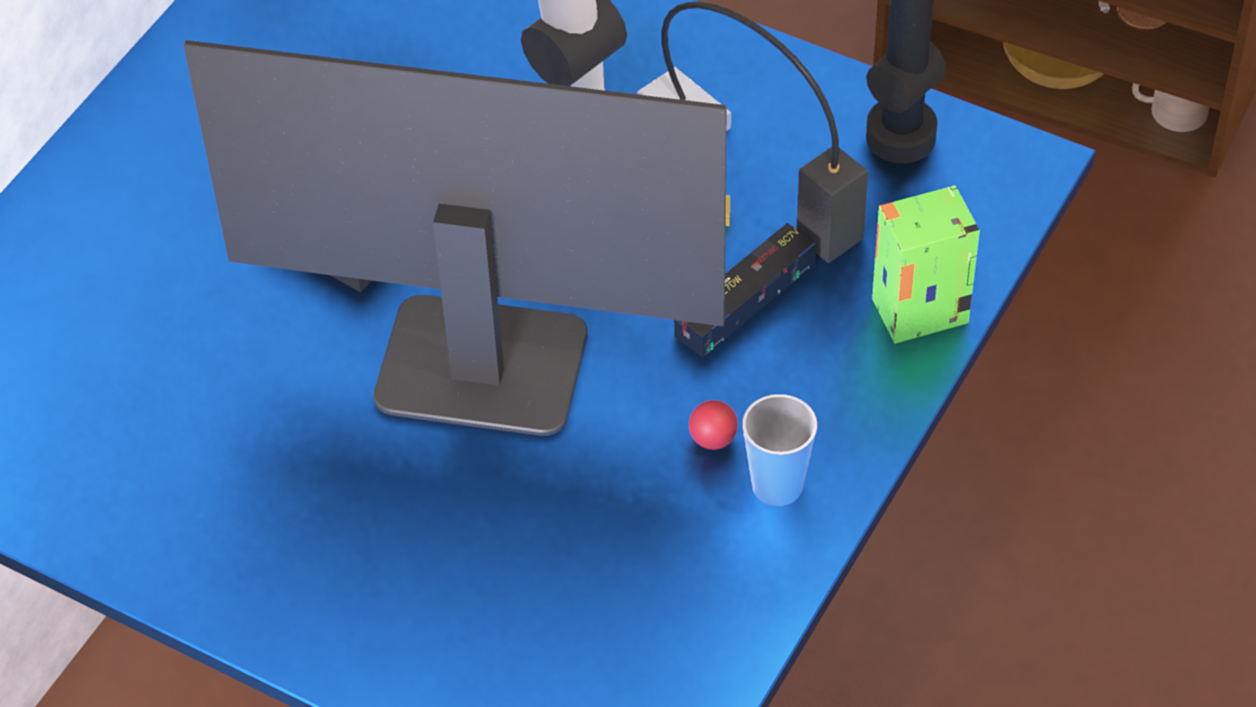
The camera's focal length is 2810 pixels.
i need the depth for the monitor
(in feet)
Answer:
10
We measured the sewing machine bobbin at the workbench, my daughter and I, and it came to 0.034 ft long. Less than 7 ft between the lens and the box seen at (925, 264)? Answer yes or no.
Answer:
no
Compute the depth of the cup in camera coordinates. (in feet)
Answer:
10
